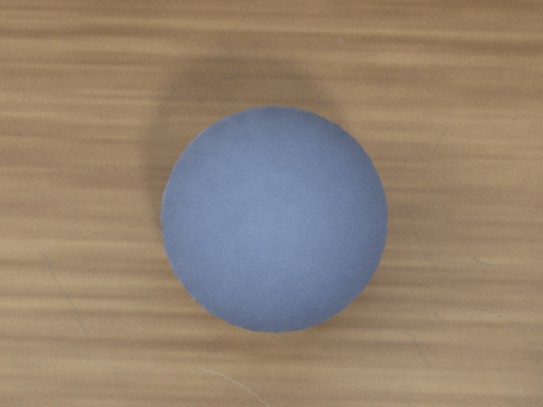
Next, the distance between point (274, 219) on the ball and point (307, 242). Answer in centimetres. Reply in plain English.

They're about 1.1 cm apart.

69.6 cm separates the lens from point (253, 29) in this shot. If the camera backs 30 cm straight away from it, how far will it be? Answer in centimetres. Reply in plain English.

Going by the figure you gave, it's 99.6 cm.

